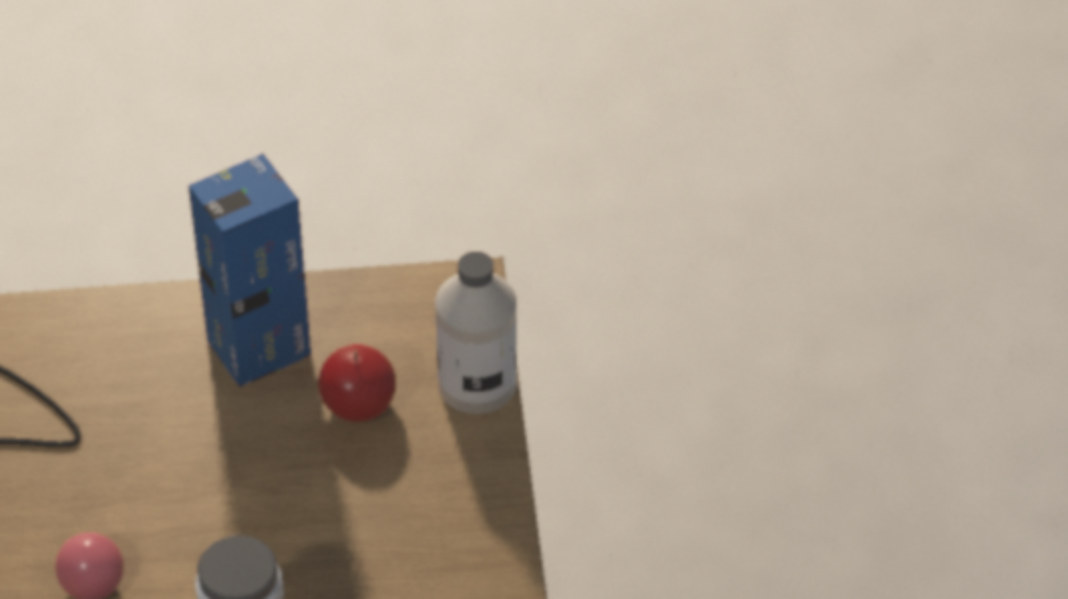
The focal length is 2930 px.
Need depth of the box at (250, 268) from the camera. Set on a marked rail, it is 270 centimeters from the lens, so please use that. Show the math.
Depth ≈ 270.0 cm (your figure)
Answer: 270.0 cm
